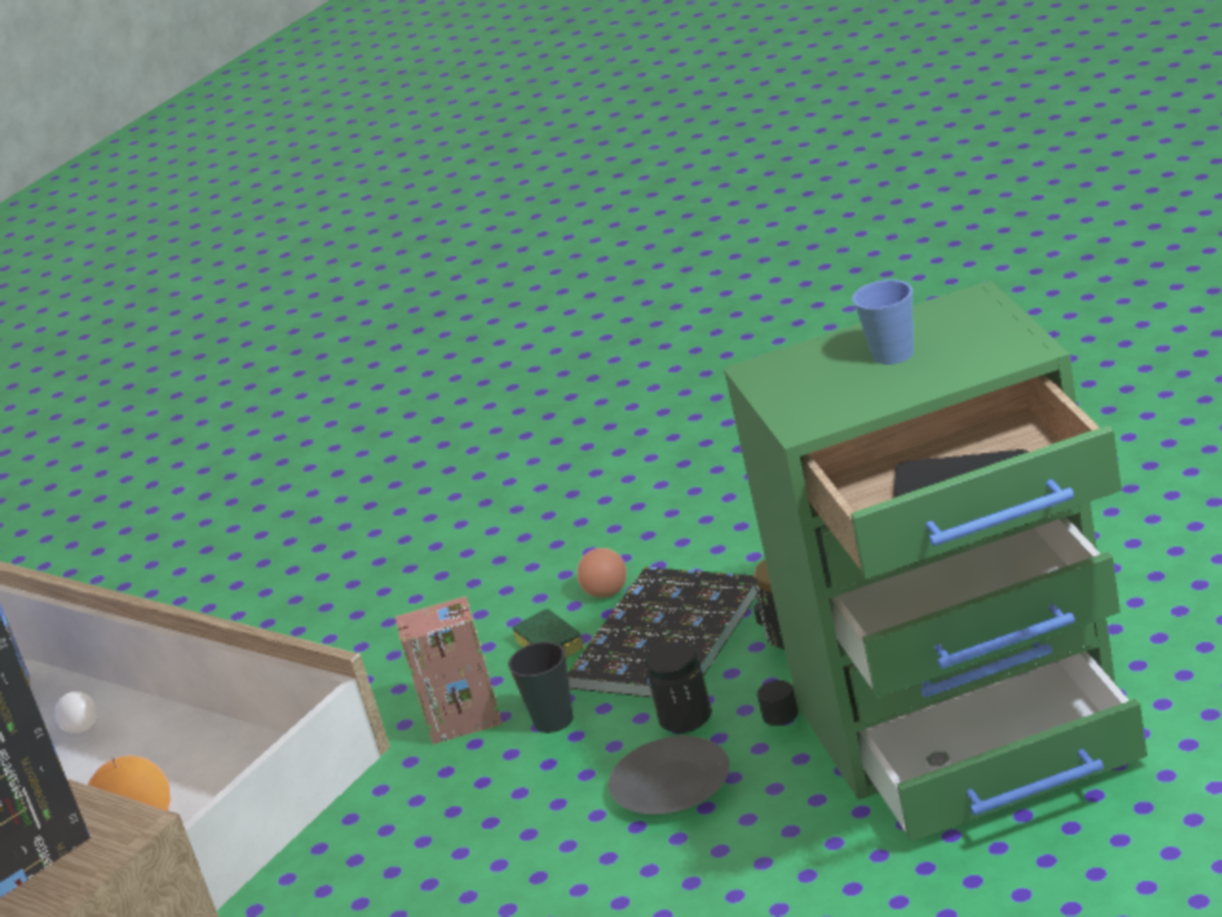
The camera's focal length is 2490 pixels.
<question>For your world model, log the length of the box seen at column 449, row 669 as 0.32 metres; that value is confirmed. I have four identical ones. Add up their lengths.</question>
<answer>1.28 metres.</answer>
